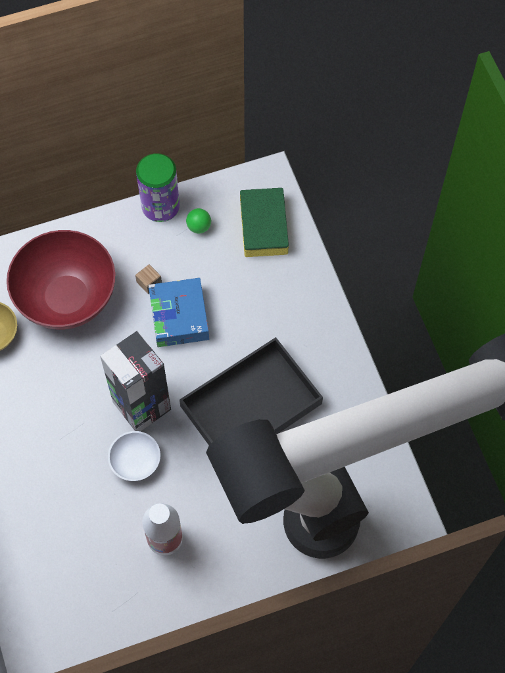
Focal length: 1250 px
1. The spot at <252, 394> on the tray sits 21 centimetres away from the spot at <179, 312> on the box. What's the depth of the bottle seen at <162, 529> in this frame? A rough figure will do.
Depth: 212 centimetres.
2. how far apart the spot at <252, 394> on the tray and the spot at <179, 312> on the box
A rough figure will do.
Straight line: 21 centimetres.
